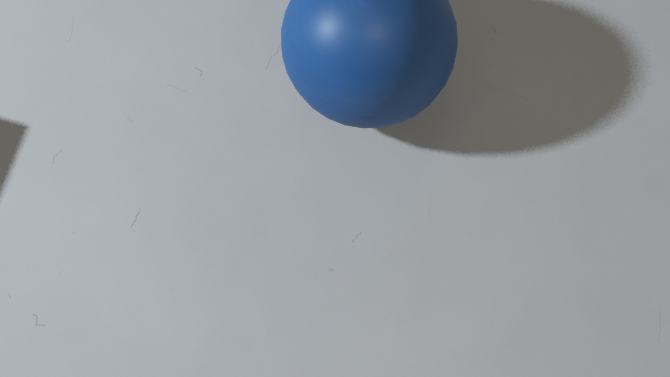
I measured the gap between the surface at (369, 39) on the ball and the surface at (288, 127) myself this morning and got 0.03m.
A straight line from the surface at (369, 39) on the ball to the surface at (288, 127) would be 0.03m long.
